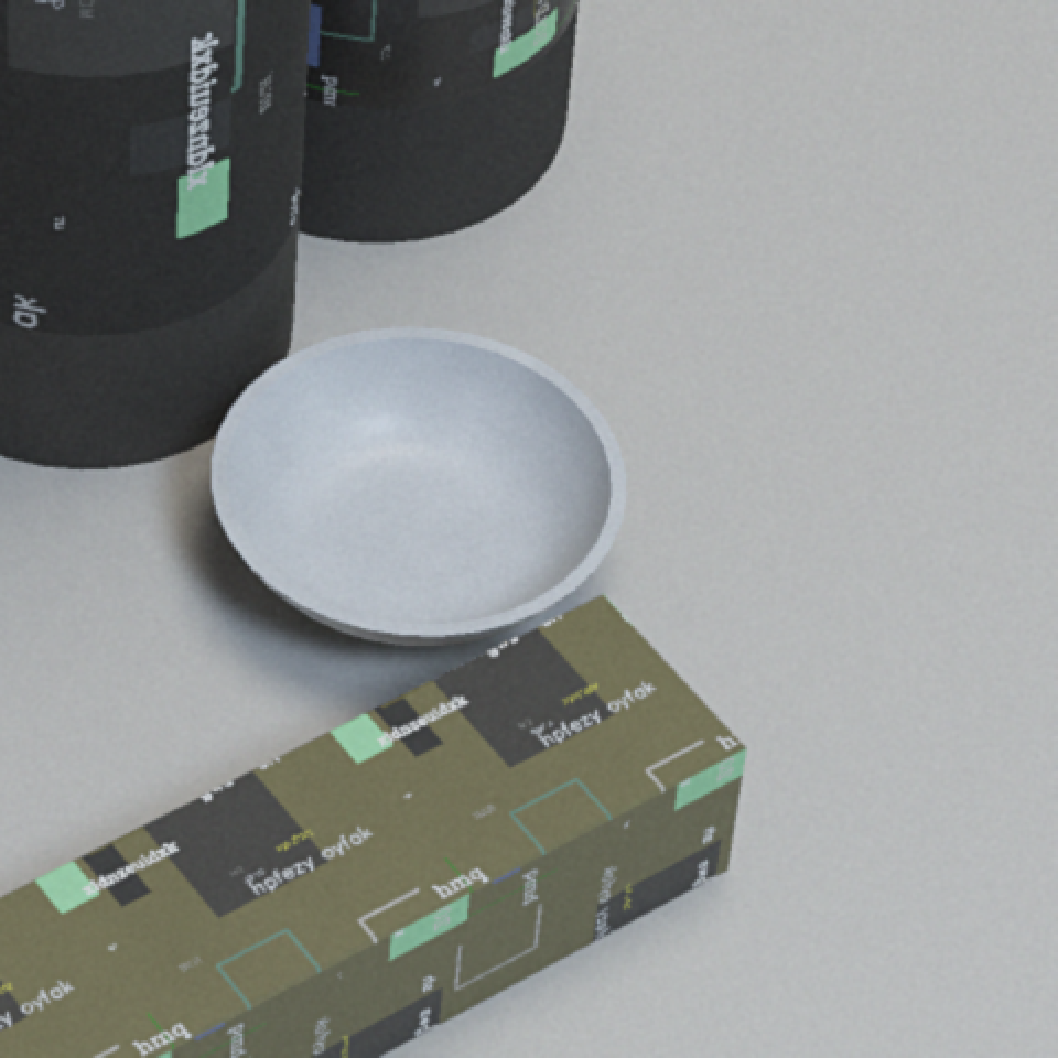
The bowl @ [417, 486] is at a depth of 1.109 m.
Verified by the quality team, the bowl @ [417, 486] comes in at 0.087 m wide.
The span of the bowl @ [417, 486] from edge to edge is 0.087 m.
